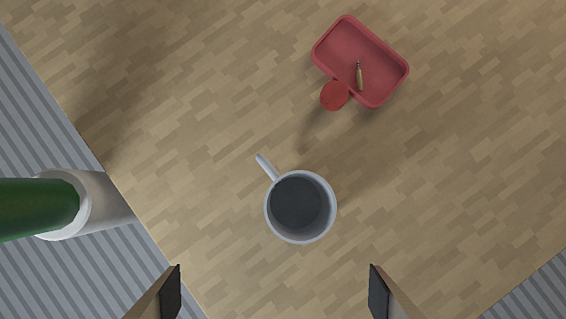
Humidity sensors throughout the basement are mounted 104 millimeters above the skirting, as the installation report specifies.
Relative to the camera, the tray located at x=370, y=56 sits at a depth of 474 millimeters.
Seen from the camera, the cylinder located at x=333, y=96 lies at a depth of 449 millimeters.
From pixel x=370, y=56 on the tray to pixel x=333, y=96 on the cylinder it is 82 millimeters.
